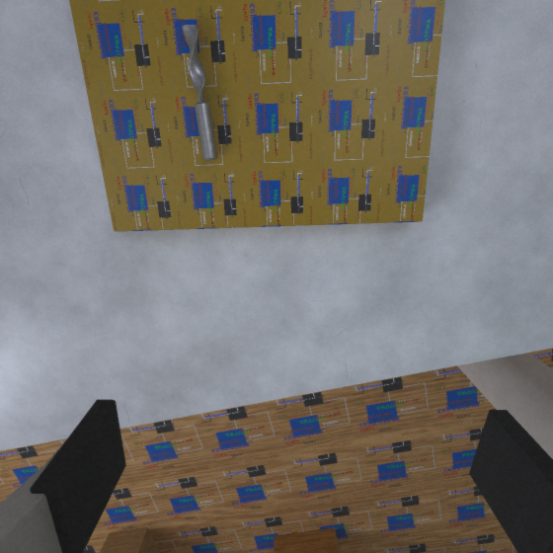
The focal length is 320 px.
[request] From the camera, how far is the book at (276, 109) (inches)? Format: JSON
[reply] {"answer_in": 8.7}
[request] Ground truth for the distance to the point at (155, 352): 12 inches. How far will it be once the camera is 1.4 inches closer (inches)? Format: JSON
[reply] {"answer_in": 10.6}
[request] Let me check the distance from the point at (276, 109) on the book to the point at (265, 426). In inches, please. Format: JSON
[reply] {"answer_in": 49.3}
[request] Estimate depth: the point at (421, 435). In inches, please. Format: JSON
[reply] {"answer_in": 49.5}
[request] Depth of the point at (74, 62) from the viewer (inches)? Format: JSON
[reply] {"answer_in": 9.1}
